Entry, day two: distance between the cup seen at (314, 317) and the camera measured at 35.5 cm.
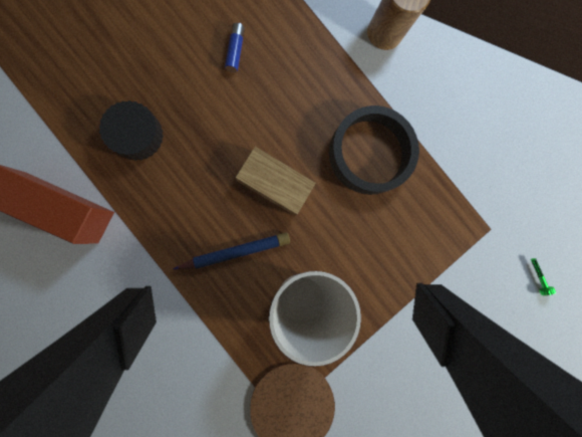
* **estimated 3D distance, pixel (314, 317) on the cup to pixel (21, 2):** 46.6 cm
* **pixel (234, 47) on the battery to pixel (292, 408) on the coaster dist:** 38.7 cm
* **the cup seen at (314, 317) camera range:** 35.5 cm
